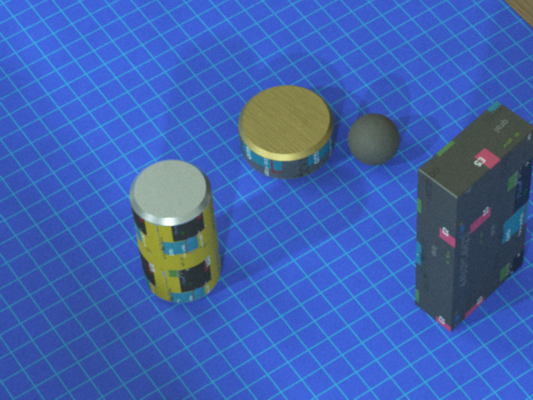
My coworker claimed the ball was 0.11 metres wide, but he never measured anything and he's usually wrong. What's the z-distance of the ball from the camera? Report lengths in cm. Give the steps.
Actual size ≈ 4.5 cm
Opposite edges: (355, 157), (392, 121)
Size in the image = √((392 − 355)² + (157 − 121)²) = 52 px
Focal length ≈ 1930 px
Depth = focal length × actual size / size in the image = 1930 × 4.5 / 52 = 167.0 cm
